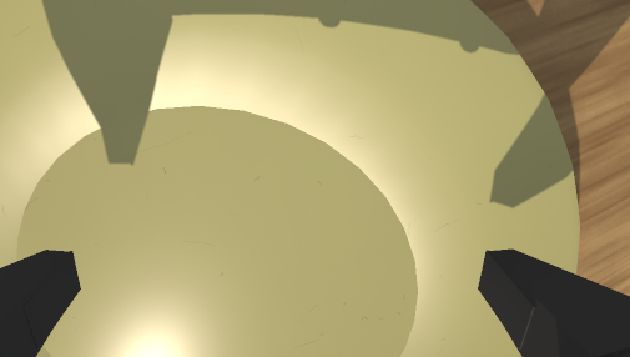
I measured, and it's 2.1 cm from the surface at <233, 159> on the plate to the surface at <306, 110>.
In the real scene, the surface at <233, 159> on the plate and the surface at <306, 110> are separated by 2.1 cm, point to point.
